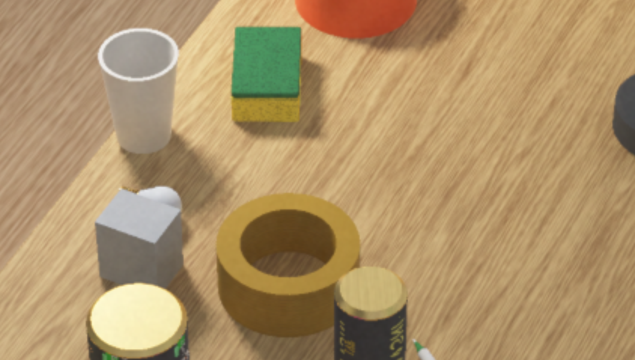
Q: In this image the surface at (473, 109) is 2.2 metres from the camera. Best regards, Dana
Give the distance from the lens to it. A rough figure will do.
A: 2.2 metres
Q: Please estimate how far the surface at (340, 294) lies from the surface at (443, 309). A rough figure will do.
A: 0.2 metres
